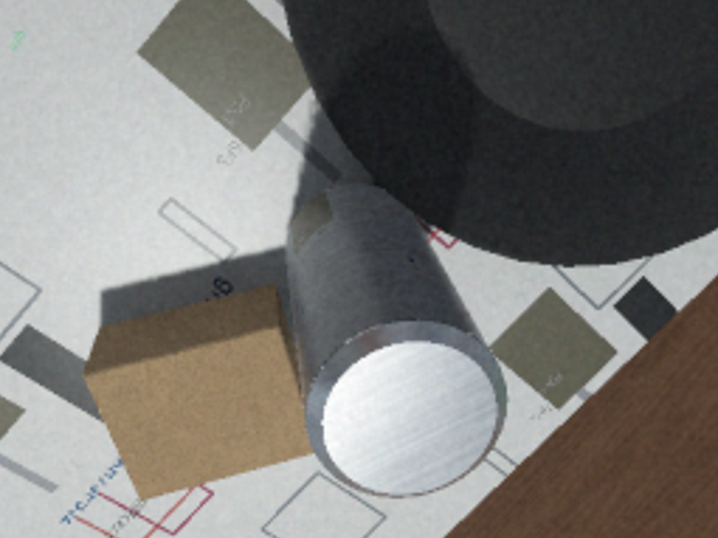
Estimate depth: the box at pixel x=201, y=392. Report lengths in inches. 12.3
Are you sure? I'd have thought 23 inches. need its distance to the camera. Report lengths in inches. 12.3
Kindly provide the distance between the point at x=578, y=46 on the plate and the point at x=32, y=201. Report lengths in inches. 8
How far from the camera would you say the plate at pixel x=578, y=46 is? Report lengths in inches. 12.7
